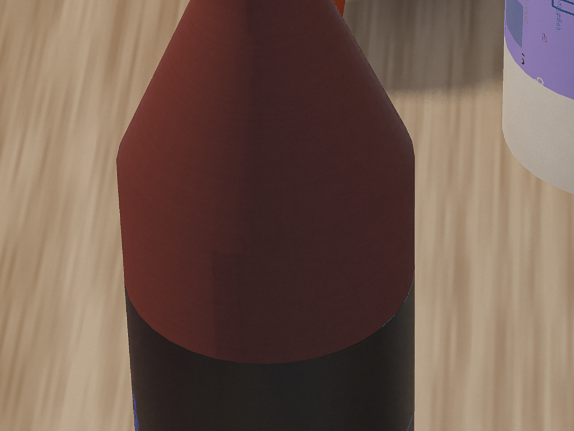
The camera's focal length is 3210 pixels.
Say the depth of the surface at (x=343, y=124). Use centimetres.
78.7
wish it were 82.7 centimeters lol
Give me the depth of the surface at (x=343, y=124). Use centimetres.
78.7
